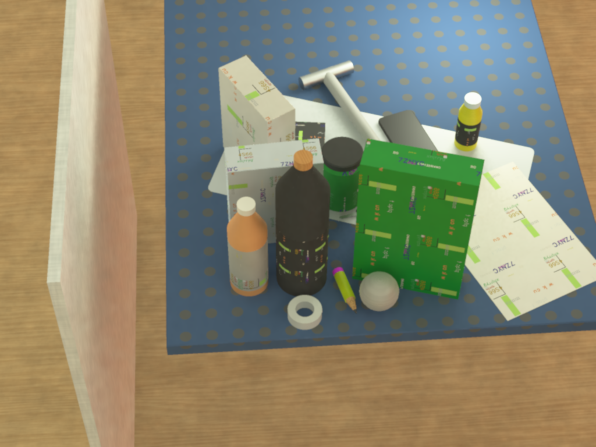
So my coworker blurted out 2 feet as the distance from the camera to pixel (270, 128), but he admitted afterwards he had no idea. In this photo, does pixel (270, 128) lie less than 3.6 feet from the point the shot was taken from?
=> no
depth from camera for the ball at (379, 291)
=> Somewhere near 6.7 feet.
